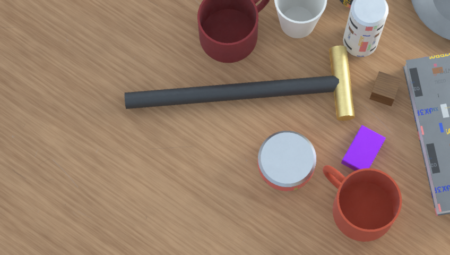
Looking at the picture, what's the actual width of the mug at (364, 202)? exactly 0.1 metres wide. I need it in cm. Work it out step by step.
Real size = 10.0 cm (your figure)
There's nothing to calculate: the width is 10.0 cm.
